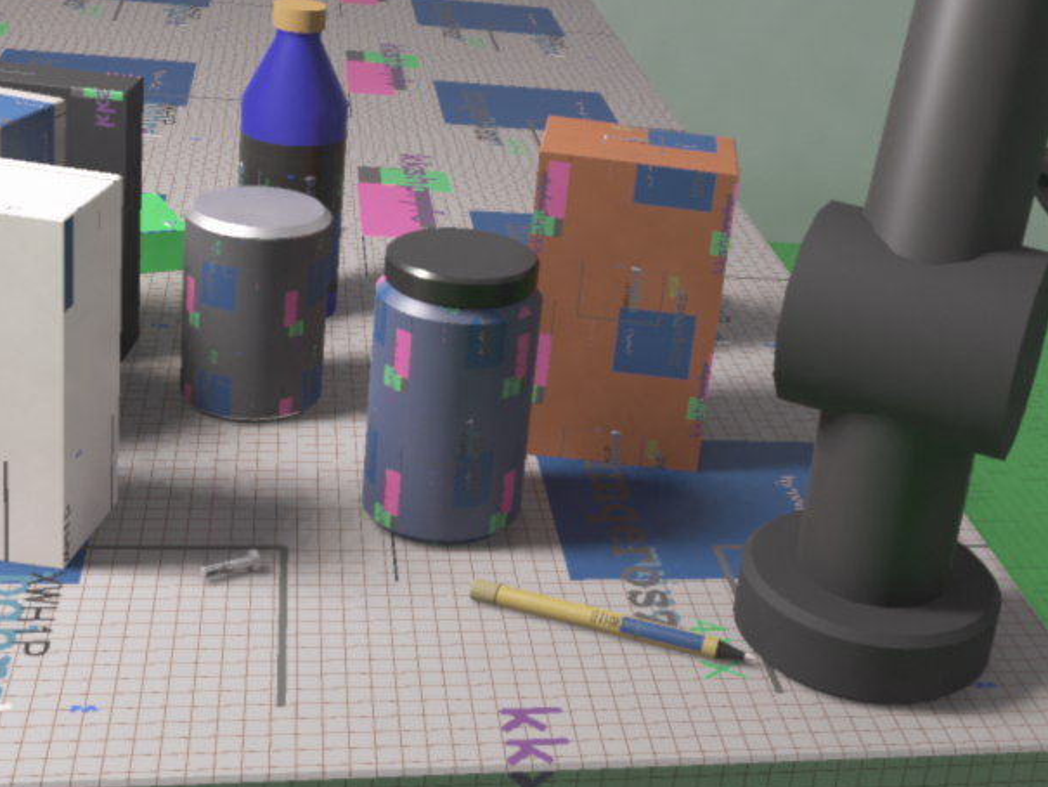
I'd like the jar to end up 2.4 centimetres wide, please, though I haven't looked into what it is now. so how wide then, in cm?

7.5

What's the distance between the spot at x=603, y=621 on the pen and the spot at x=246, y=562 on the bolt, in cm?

16.2

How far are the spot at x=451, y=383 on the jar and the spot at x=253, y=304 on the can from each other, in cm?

15.6

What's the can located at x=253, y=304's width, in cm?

7.2

